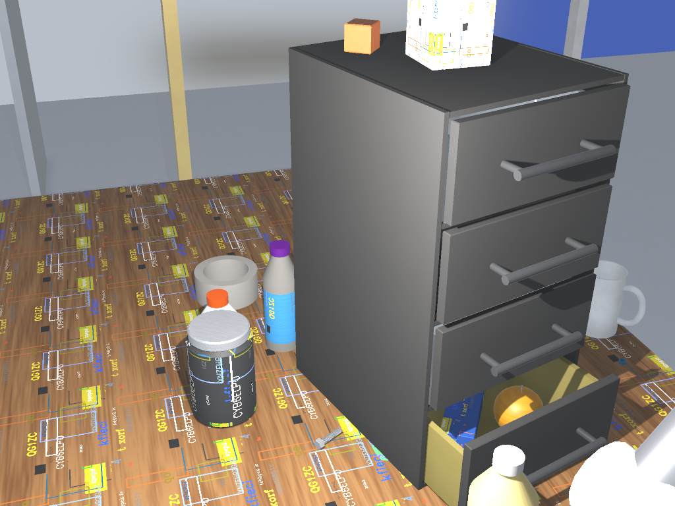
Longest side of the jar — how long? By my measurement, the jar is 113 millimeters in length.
That's given as 113 millimeters.
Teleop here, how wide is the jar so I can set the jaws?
62 millimeters wide.
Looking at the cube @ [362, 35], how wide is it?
30 millimeters wide.
